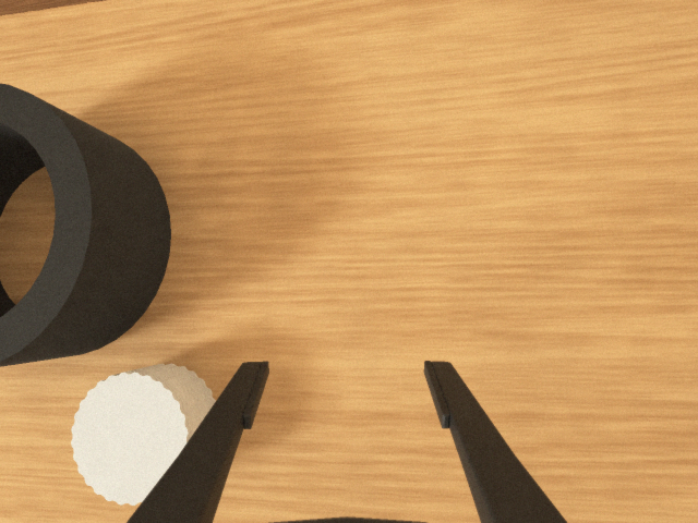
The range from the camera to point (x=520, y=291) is 6.8 inches.
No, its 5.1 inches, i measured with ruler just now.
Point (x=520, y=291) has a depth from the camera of 5.1 inches.
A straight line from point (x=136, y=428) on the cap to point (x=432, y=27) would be 5.7 inches long.
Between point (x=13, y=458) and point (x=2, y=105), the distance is 4.5 inches.
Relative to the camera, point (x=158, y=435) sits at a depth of 4.9 inches.
